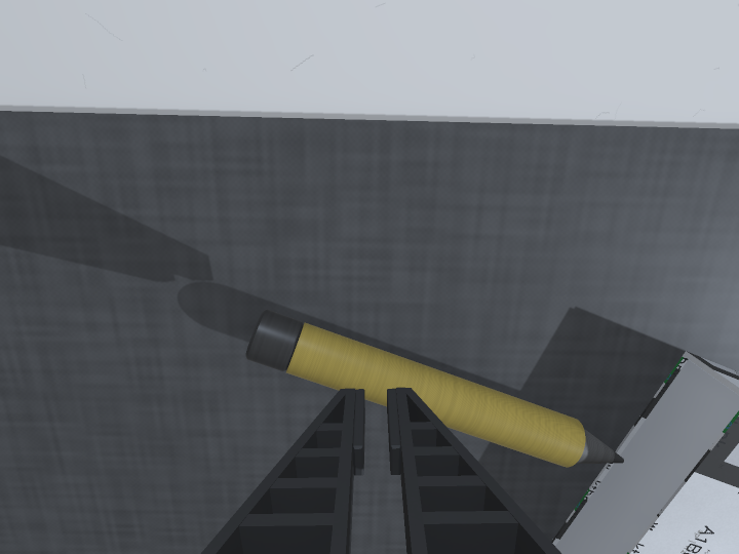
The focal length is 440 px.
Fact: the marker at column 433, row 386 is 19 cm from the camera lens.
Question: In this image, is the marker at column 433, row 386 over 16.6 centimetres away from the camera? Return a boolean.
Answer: true

